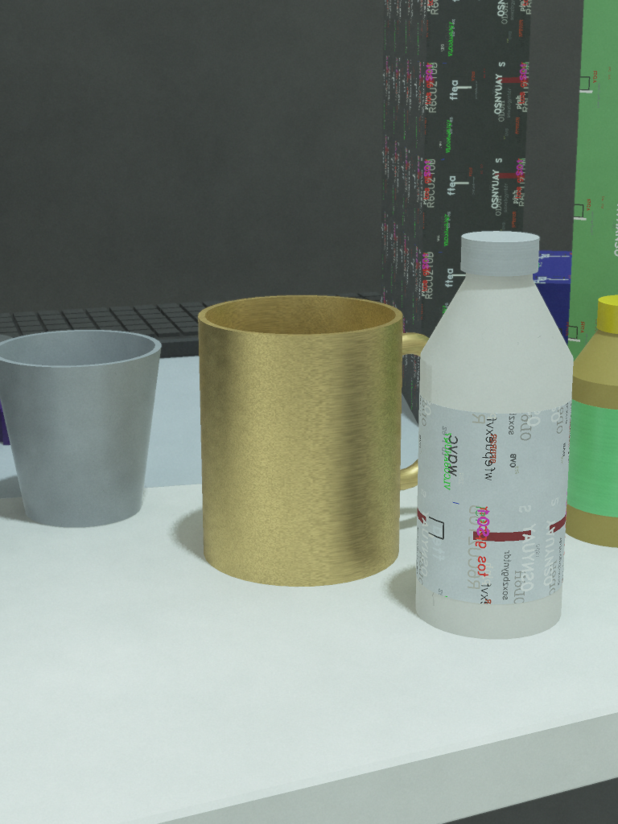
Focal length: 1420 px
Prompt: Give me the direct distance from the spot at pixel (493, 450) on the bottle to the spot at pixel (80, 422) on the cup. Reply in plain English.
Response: roughly 21.7 cm

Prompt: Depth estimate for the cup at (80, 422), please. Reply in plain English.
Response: Somewhere near 66.5 cm.

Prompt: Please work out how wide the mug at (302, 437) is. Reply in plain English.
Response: I'd estimate 8.8 cm.

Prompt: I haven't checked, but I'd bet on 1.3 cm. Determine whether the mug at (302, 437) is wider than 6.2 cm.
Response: yes

